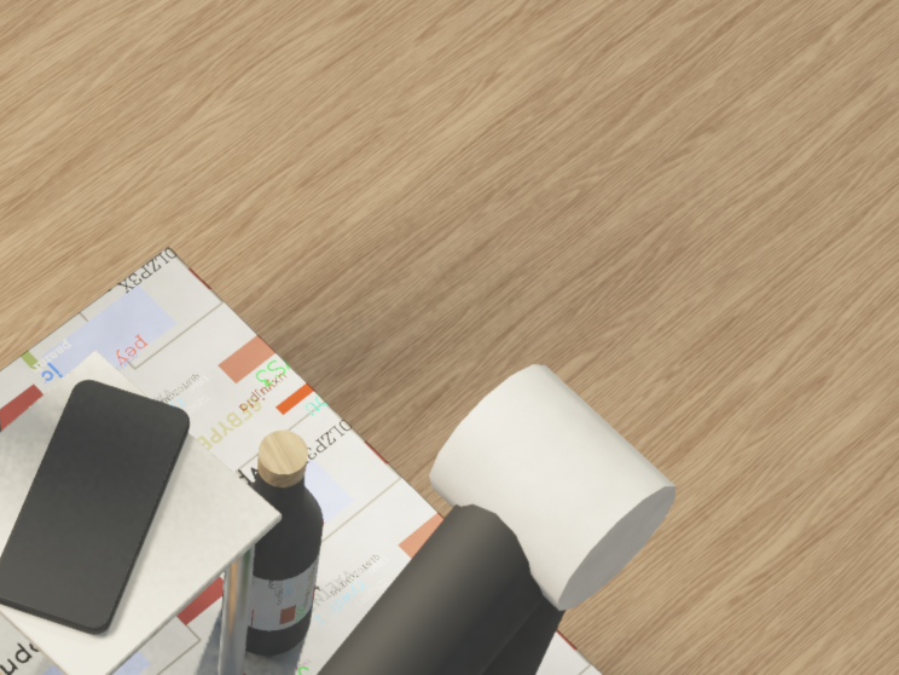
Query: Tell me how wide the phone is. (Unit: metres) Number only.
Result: 0.07
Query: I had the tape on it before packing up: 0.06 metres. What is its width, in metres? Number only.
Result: 0.06
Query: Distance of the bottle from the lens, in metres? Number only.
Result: 1.59
